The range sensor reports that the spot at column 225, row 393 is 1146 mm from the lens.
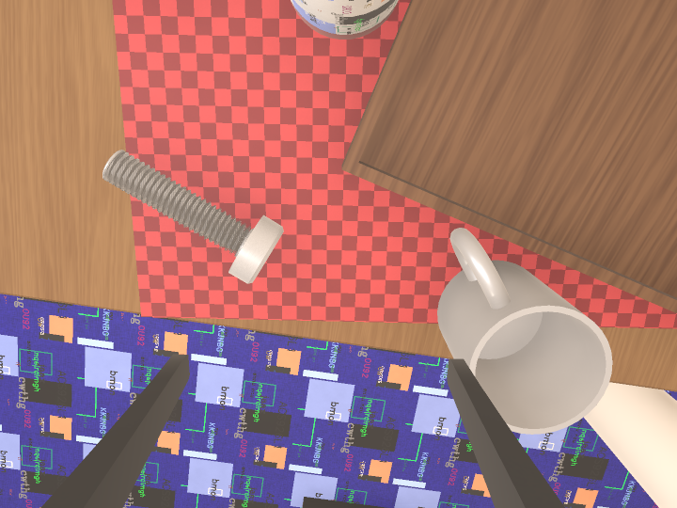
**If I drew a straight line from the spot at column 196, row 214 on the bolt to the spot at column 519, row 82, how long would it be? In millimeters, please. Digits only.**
191

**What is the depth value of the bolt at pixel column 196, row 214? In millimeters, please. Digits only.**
258

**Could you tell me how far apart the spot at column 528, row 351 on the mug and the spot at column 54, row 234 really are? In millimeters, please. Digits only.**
300

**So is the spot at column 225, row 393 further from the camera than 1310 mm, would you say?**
no

